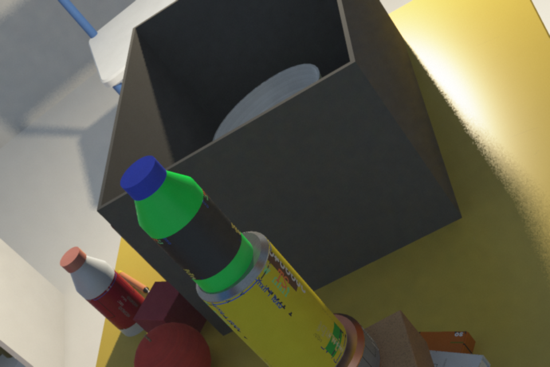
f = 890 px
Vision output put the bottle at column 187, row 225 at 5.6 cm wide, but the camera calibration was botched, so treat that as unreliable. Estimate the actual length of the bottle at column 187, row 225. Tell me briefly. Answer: Along its longest axis, the bottle at column 187, row 225 measures 11.2 cm.
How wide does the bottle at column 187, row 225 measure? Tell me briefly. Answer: The physical width of the bottle at column 187, row 225 comes out to 4.8 cm.
